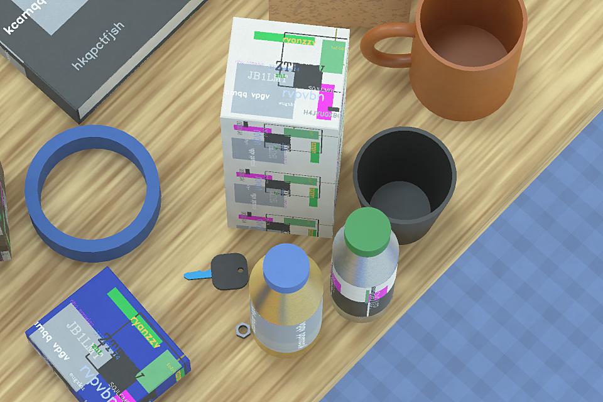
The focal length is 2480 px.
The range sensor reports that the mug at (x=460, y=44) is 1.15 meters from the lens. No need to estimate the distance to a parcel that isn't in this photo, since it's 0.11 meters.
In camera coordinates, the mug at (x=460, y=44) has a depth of 1.15 meters.
